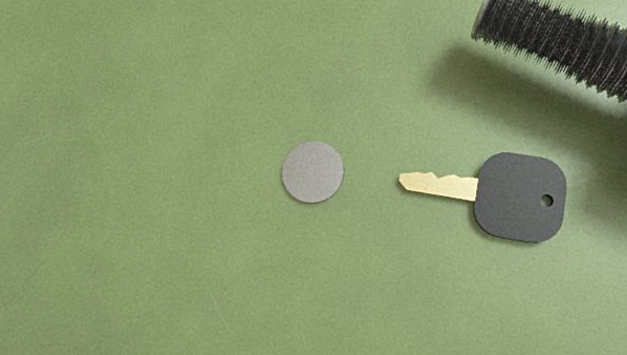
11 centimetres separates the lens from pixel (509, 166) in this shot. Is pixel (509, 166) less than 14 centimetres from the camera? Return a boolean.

True

